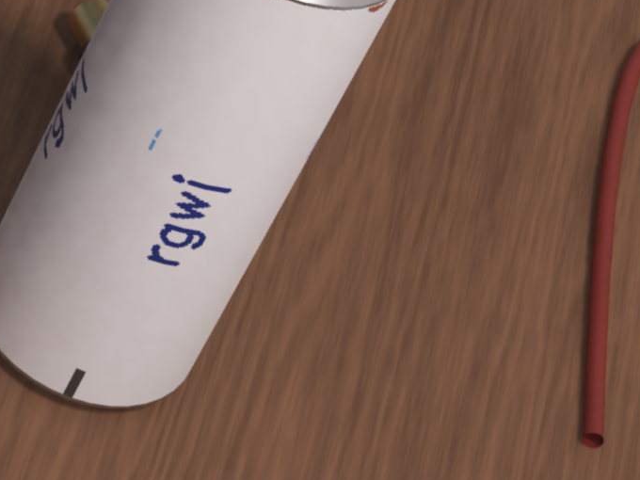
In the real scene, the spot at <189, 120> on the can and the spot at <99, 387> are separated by 8 centimetres, point to point.
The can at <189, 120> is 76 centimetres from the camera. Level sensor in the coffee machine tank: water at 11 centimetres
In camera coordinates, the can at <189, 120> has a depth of 76 centimetres.
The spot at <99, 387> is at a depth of 81 centimetres.
